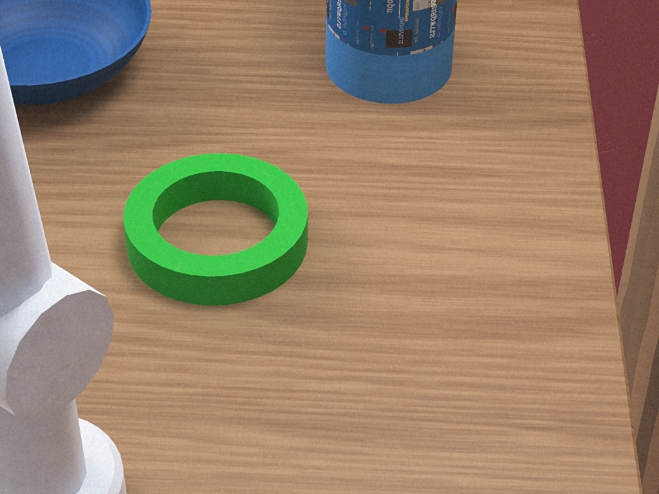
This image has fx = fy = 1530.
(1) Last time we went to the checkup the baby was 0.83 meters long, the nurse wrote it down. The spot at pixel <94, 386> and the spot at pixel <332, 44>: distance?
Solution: 0.31 meters
